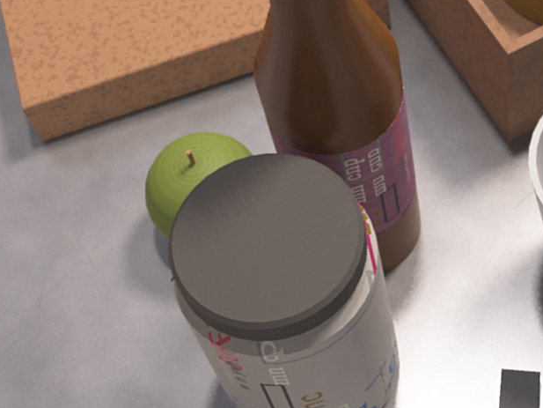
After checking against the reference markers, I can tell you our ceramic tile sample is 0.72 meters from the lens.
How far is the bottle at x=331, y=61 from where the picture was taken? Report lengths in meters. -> About 0.466 meters
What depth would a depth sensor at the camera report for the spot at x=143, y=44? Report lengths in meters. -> About 0.657 meters
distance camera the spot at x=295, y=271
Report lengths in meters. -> About 0.464 meters
